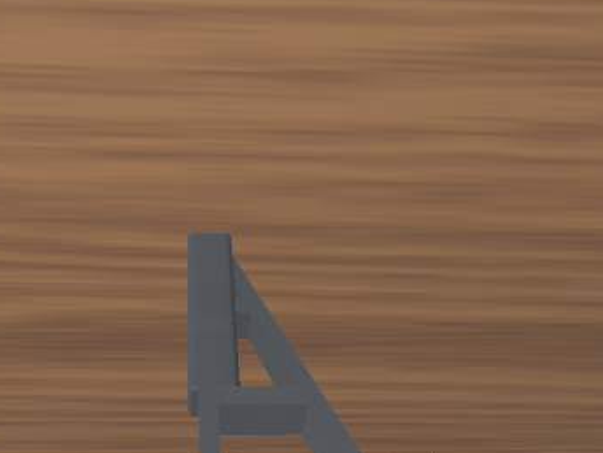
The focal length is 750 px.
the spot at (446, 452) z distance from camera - 49.3 cm
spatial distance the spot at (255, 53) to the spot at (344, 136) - 4.9 cm
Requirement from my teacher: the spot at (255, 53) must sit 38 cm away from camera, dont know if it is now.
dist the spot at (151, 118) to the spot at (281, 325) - 14.4 cm
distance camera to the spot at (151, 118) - 24.2 cm
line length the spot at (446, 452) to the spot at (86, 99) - 35.3 cm
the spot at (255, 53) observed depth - 22.6 cm
